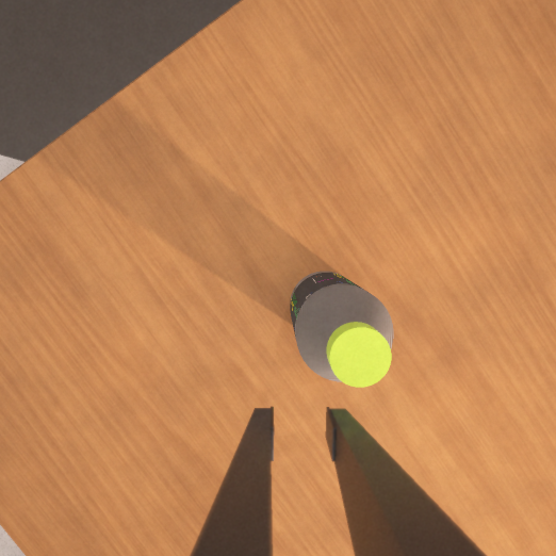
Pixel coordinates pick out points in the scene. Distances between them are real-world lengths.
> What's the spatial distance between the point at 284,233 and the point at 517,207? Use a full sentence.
The point at 284,233 and the point at 517,207 are 18.9 centimeters apart.
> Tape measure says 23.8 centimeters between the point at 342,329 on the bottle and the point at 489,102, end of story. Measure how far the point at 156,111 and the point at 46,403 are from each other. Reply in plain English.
Straight-line distance, the point at 156,111 to the point at 46,403: 25 centimeters.
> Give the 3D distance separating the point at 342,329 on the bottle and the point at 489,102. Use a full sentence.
The point at 342,329 on the bottle and the point at 489,102 are 23.8 centimeters apart.
